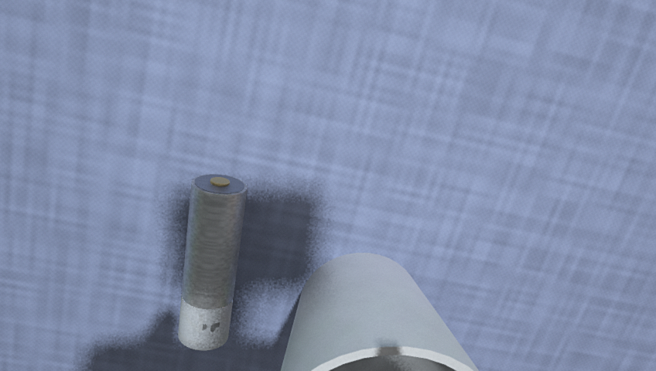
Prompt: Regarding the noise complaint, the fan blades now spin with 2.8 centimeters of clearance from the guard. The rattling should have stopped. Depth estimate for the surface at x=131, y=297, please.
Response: I'd say 23.6 centimeters.

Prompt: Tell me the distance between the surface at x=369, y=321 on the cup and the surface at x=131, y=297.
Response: Around 11.7 centimeters, point to point.

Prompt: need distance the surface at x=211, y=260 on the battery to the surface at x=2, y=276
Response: 9.5 centimeters or so.

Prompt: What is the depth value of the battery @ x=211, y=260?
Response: Its depth is about 20.7 centimeters.

